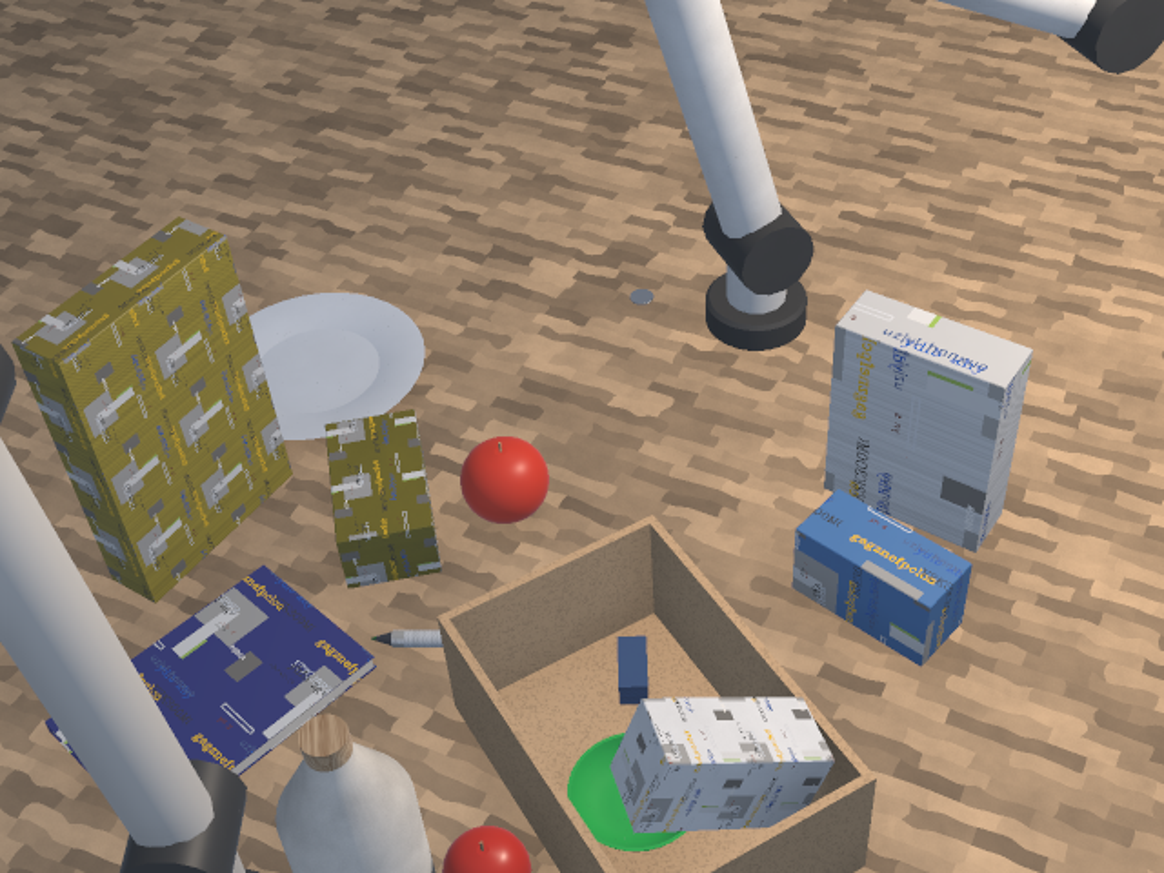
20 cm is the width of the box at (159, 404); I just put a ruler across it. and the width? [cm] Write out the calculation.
Physical span: about 20.0 cm (from the question)
Answer: 20.0 cm
